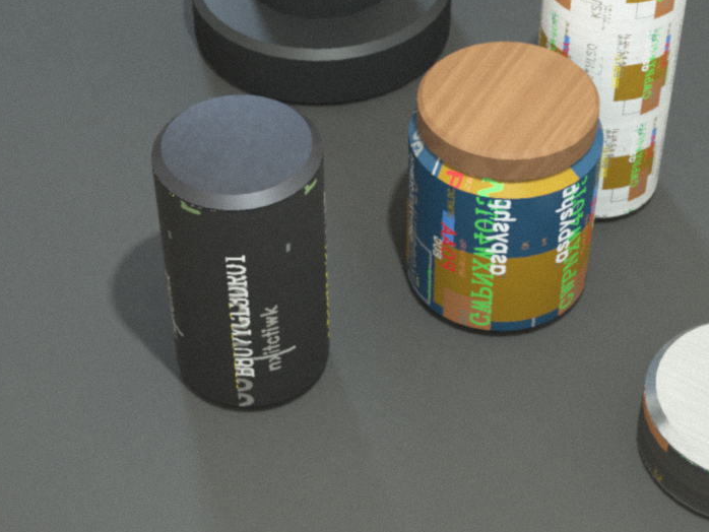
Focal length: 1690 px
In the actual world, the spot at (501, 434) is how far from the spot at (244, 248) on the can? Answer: Somewhere around 14.2 cm.
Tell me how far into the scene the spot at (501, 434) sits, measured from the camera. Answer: Estimated at 70.2 cm.
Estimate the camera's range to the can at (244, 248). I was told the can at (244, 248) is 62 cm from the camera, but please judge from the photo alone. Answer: 64.2 cm from the camera.
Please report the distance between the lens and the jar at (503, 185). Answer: 67.9 cm or so.
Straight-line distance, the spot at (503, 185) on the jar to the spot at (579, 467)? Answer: Just about 11.9 cm.
